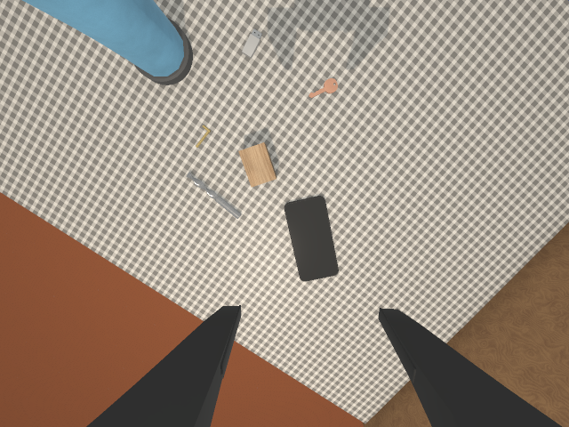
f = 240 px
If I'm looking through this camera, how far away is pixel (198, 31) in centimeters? 37.5 centimeters
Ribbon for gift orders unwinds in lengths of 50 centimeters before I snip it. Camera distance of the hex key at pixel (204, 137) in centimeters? 40.2 centimeters
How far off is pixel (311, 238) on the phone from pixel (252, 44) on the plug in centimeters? 32.6 centimeters
